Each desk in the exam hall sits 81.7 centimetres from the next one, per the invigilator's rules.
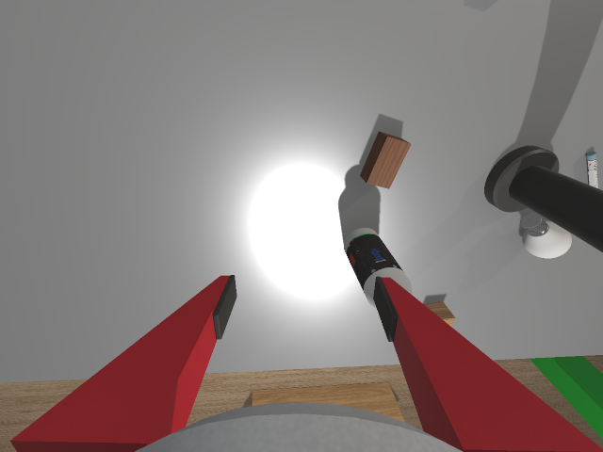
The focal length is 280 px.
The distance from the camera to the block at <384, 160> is 31.8 centimetres.
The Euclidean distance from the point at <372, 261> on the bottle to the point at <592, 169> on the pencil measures 34.6 centimetres.
